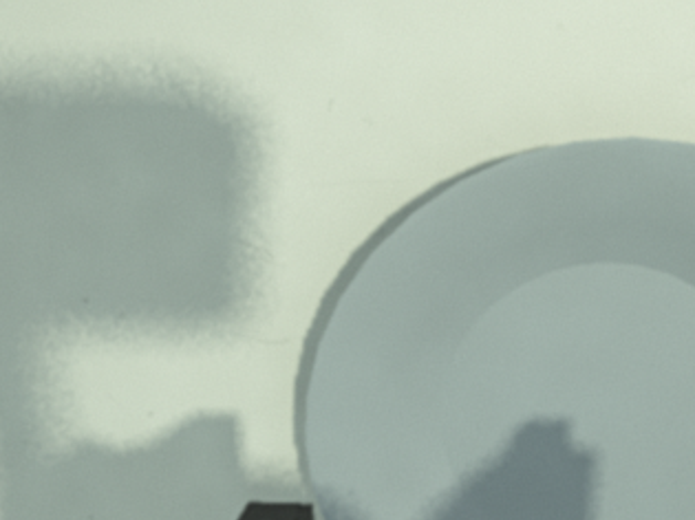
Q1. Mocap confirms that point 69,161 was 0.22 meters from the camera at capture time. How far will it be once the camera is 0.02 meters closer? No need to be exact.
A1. Going by the figure you gave, it's 0.2 meters.

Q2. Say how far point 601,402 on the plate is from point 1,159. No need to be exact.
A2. I get 0.16 meters.

